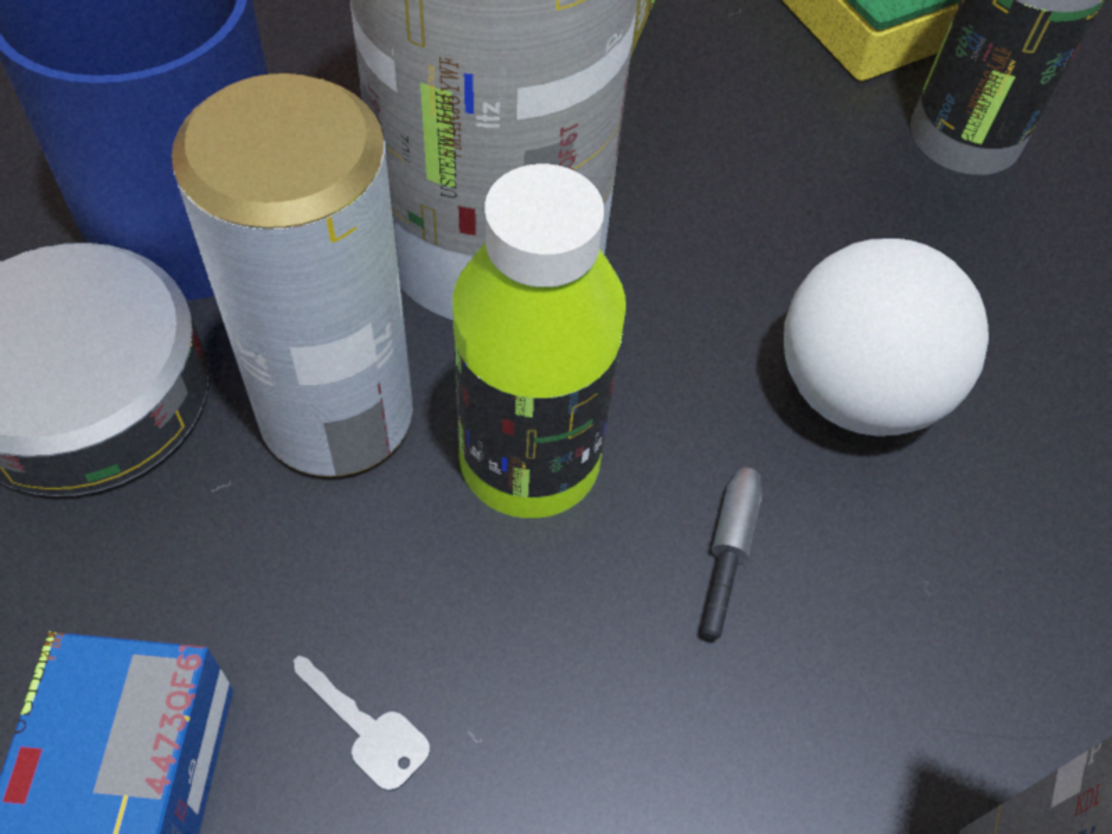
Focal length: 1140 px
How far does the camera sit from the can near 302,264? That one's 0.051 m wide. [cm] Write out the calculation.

Physical size ≈ 5.1 cm, as given
Endpoints: (219, 303), (394, 244)
Apparent size = √((394 − 219)² + (303 − 244)²) = 185 px
Depth = focal length × physical size ÷ apparent size = 1140 × 5.1 ÷ 185 = 31.4 cm
